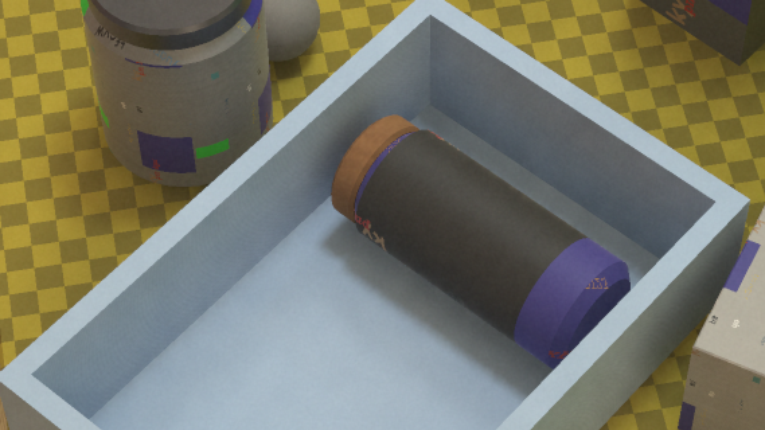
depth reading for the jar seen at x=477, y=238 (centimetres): 111
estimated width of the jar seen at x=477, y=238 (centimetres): 6
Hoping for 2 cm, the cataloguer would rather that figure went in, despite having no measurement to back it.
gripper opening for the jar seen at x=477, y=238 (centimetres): 6
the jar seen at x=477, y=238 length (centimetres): 15
